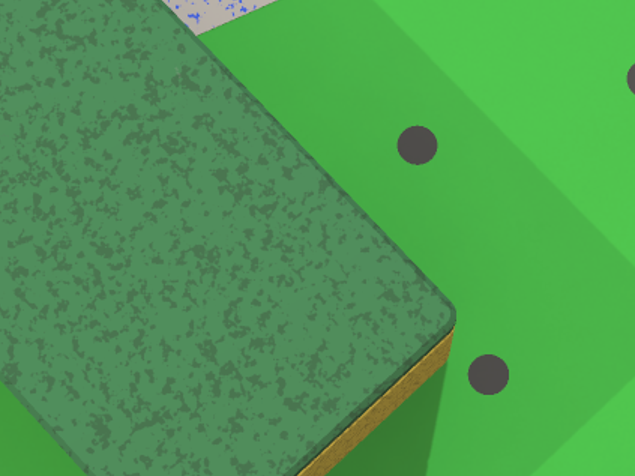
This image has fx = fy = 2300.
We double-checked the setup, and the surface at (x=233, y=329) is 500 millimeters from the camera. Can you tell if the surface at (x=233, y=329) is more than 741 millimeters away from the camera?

No.

